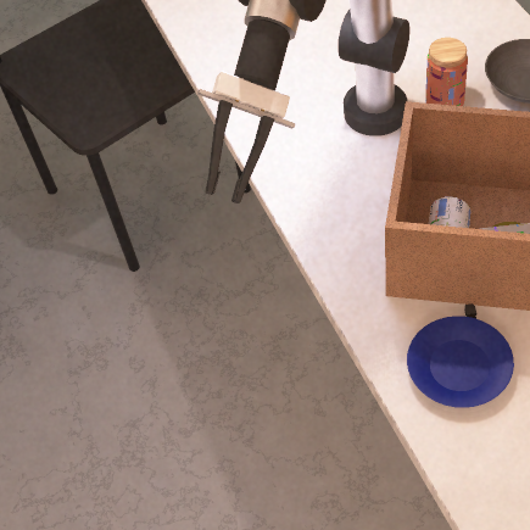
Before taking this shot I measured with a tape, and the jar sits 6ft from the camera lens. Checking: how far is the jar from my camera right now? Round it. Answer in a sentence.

The camera sees the jar at a depth of 6ft.

